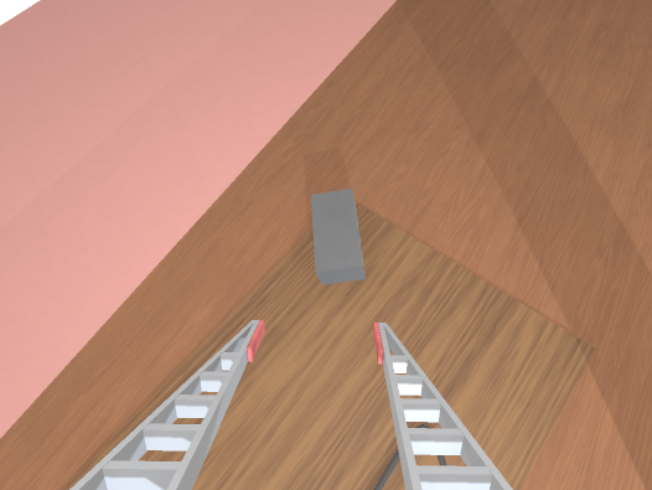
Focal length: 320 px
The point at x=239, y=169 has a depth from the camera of 1761 mm.
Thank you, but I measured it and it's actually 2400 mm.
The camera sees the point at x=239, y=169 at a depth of 2400 mm.
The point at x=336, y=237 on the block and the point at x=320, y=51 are 2982 mm apart.
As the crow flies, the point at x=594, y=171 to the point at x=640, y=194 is 68 mm.
